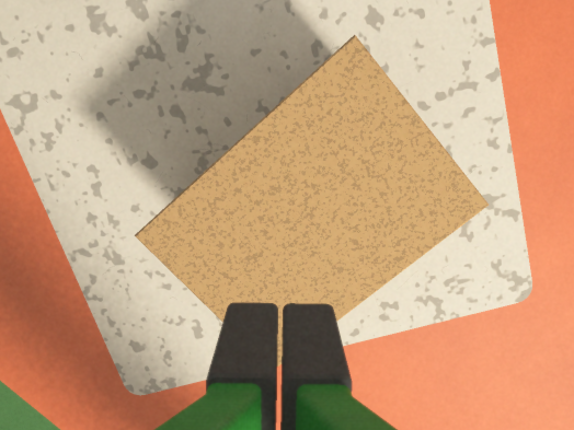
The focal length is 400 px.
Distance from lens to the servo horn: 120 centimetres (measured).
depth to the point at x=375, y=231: 18.7 centimetres
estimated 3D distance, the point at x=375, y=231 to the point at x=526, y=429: 24.9 centimetres
